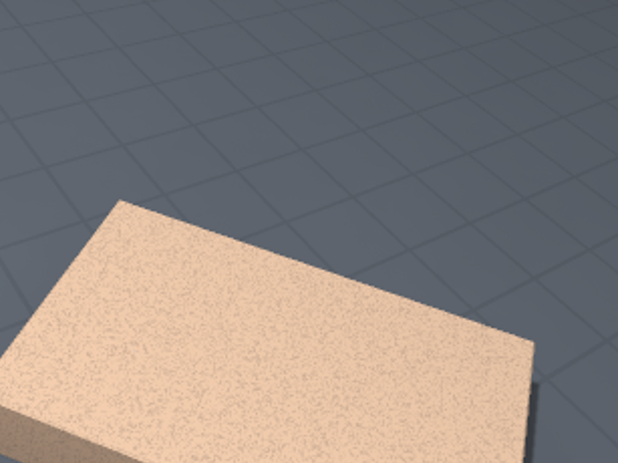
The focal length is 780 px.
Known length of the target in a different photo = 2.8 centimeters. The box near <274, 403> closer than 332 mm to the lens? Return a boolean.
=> True
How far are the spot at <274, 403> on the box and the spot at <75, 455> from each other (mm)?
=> 61 mm
